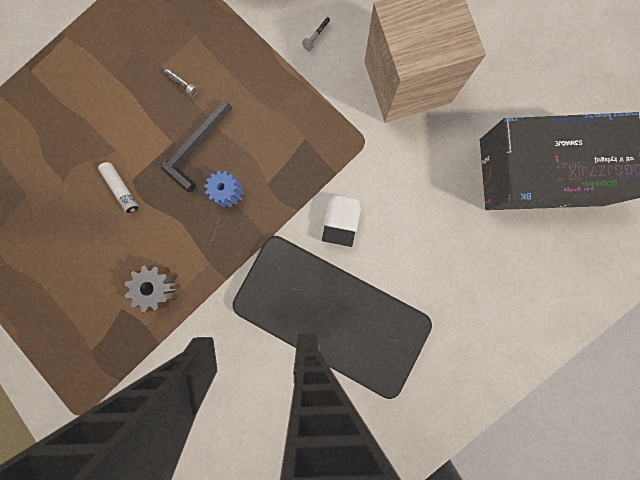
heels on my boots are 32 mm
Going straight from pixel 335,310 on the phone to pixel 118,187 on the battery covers 197 mm.
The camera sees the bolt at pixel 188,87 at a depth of 245 mm.
